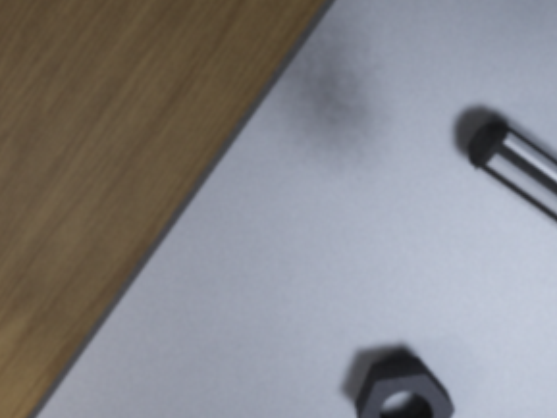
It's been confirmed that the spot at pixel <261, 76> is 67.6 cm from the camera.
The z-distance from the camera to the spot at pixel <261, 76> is 67.6 cm.
